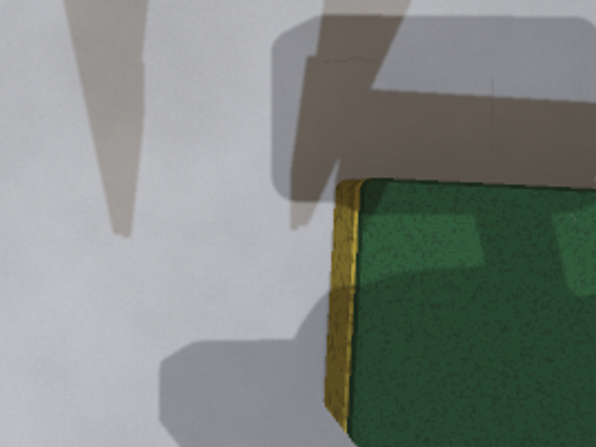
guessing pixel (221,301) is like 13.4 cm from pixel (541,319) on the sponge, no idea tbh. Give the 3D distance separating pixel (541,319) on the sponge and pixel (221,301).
approx. 7.8 cm

